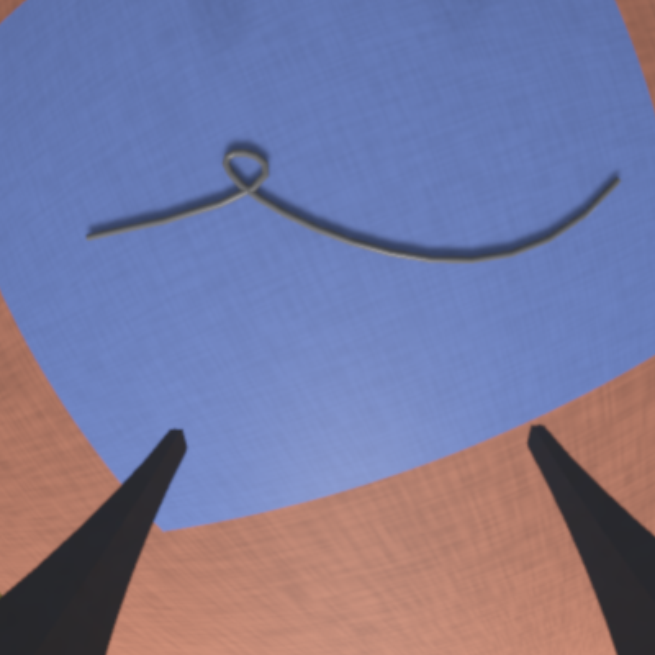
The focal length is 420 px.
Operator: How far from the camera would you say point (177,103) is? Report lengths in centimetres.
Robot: 16.7 cm
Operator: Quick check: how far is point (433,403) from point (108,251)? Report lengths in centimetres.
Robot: 19.3 cm
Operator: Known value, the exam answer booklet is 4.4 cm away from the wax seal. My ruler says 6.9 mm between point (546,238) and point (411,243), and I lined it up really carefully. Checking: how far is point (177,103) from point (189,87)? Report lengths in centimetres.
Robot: 0.9 cm
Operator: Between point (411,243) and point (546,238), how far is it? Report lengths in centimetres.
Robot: It looks closer to 6.9 cm, so I'd double-check that 6.9 mm.
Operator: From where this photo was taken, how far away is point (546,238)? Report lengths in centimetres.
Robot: 18.2 cm
